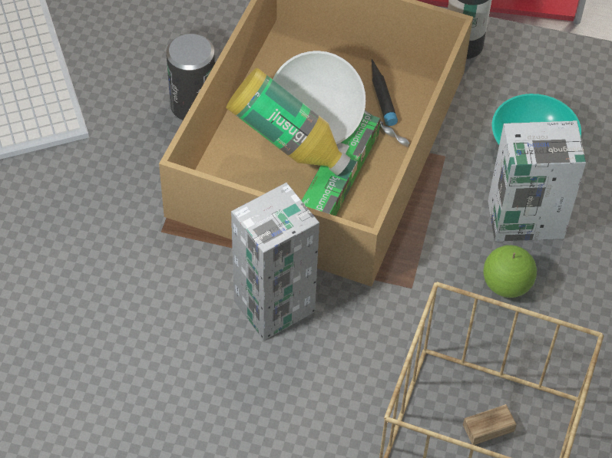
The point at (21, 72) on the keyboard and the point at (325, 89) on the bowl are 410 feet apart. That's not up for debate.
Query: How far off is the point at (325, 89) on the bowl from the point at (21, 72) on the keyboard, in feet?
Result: I think there's been a mix-up: it looks like 1.5 feet, not 410 feet.
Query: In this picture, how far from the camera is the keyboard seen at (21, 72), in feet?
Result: 7.1 feet
